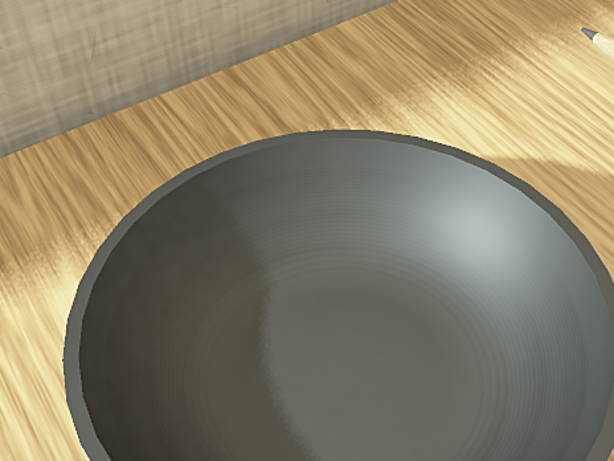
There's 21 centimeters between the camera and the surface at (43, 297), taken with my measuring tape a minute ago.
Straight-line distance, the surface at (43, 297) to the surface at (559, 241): 11.9 centimeters.
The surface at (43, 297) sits 21 centimeters from the camera.
